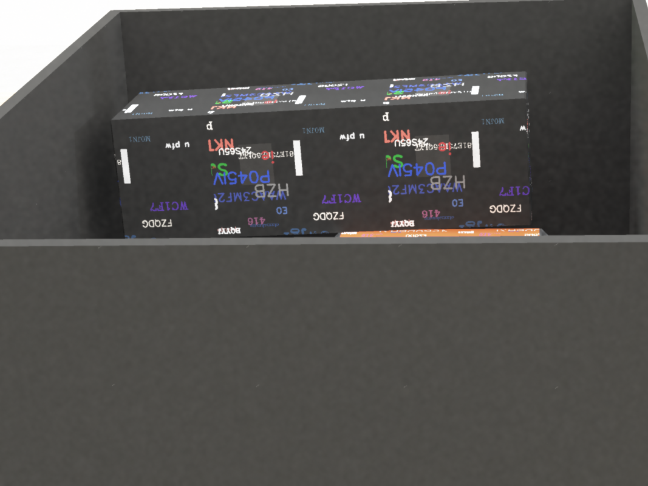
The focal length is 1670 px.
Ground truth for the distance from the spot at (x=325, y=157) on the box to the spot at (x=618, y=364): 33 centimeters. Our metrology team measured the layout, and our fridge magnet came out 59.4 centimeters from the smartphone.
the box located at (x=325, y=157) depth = 89.9 centimeters
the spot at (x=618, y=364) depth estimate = 59.9 centimeters
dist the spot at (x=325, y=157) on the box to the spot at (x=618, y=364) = 33 centimeters
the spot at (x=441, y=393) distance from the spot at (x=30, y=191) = 30.3 centimeters
